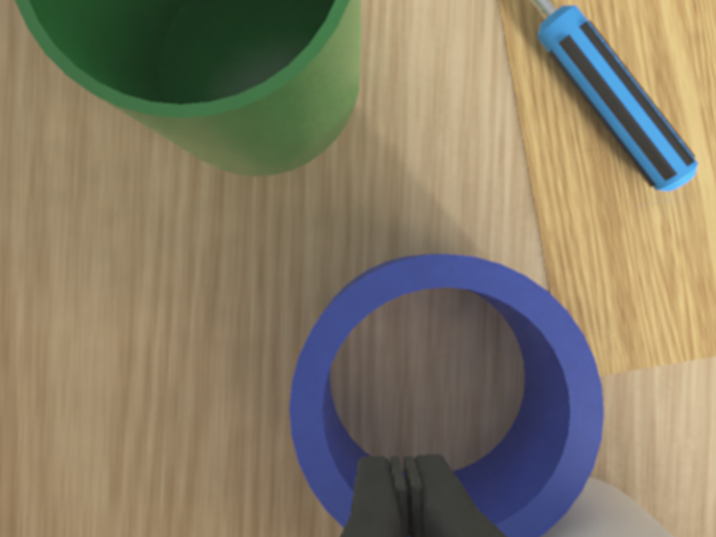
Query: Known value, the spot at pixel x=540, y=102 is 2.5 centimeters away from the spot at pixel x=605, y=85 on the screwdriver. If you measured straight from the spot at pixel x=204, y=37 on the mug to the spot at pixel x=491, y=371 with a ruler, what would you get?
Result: Approx. 17.4 centimeters
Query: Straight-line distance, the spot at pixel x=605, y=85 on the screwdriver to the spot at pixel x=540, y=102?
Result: 2.5 centimeters
